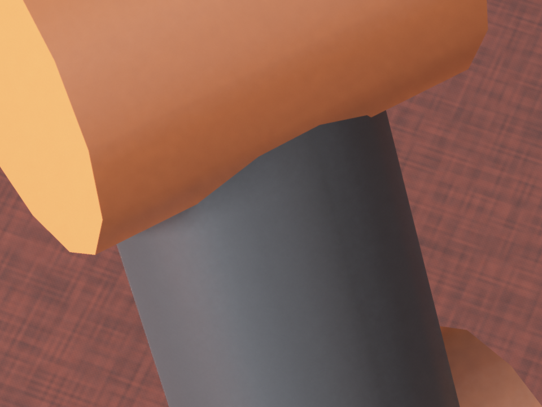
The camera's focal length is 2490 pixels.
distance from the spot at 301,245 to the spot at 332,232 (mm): 8
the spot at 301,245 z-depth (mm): 542
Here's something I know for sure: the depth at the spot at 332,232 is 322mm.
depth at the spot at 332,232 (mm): 322
